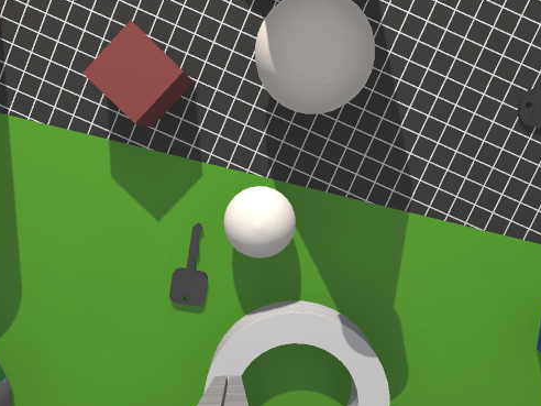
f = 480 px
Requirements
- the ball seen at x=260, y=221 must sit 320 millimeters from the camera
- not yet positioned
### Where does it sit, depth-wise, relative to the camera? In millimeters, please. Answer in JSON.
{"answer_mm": 268}

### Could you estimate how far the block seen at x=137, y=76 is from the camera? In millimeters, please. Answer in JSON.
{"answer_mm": 264}

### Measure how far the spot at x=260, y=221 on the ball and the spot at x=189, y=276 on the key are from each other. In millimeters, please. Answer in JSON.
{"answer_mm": 73}

